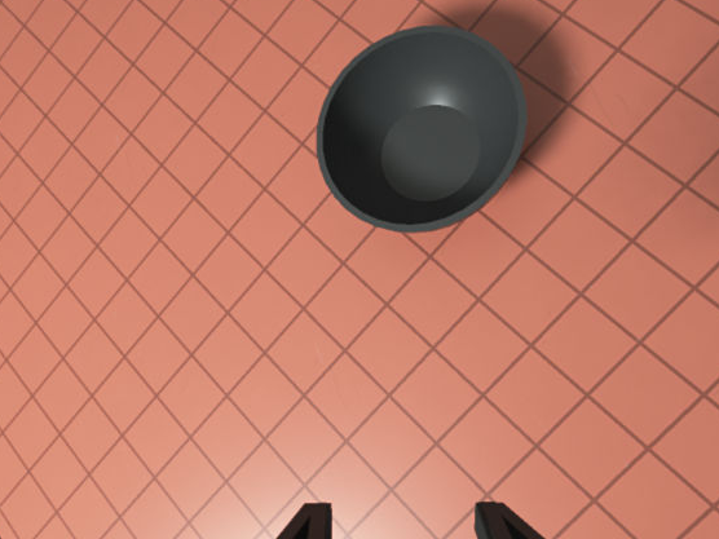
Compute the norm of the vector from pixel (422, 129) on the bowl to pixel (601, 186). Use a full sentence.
Taking depth into account, pixel (422, 129) on the bowl and pixel (601, 186) are 8.1 cm apart.
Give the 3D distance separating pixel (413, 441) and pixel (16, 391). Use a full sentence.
The direct distance between pixel (413, 441) and pixel (16, 391) works out to 22.9 cm.
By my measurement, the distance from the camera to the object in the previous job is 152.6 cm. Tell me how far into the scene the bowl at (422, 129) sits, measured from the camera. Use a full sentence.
The range from the camera to the bowl at (422, 129) is 28.1 cm.
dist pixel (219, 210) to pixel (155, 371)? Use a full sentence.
Measured point to point, pixel (219, 210) and pixel (155, 371) are 9 cm apart.
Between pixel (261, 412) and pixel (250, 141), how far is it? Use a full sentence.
The vector from pixel (250, 141) to pixel (261, 412) has a length of 13.7 cm.
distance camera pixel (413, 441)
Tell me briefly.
The z-distance from the camera to pixel (413, 441) is 26.4 cm.
